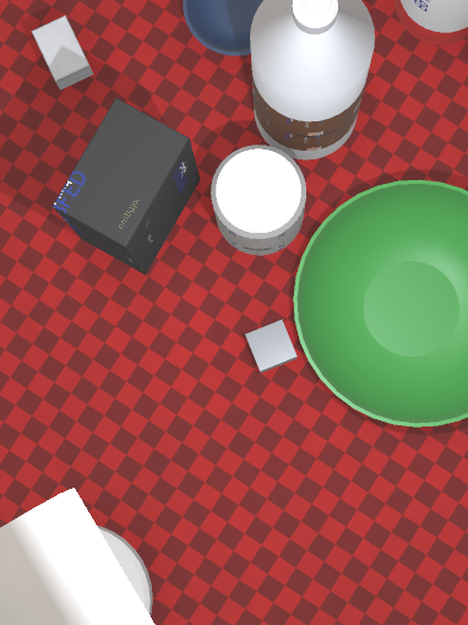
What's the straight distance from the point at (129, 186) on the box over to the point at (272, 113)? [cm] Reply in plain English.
It's about 12.9 cm.
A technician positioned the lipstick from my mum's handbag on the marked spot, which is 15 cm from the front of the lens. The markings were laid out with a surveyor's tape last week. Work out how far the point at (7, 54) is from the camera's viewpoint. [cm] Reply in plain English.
Roughly 134.2 cm from the viewpoint.
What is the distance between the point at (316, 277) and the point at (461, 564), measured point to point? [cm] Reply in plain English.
26 cm
